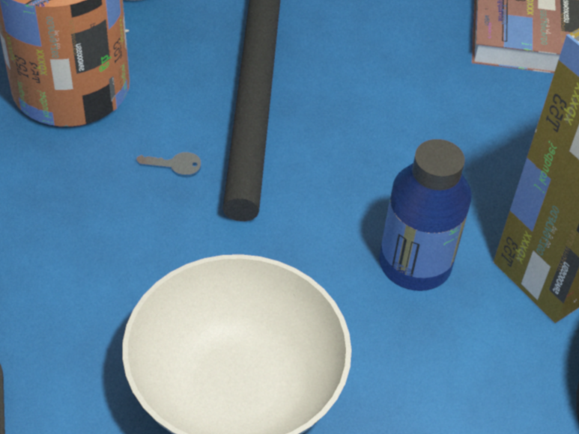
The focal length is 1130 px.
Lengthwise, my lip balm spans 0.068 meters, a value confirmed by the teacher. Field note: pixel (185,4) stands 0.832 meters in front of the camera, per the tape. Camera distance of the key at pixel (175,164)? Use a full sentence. Relative to the camera, the key at pixel (175,164) sits at a depth of 0.73 meters.
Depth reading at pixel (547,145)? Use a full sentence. The distance between the lens and pixel (547,145) is 0.602 meters.
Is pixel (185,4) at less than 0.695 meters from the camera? Nope.
